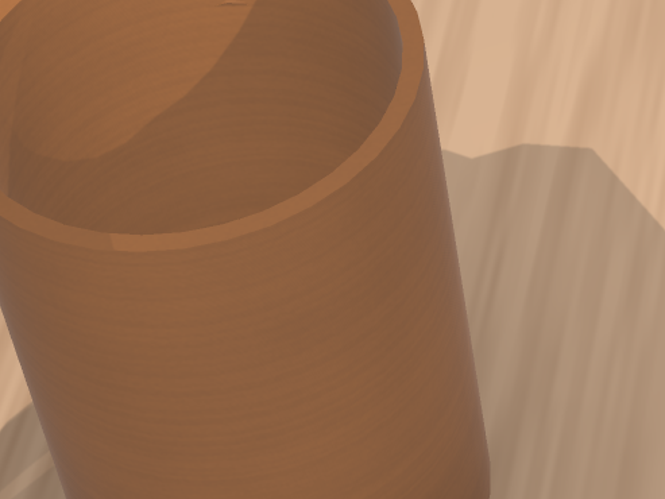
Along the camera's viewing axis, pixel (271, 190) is 424 mm out.
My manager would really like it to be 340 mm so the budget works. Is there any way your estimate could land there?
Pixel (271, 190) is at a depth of 424 mm.
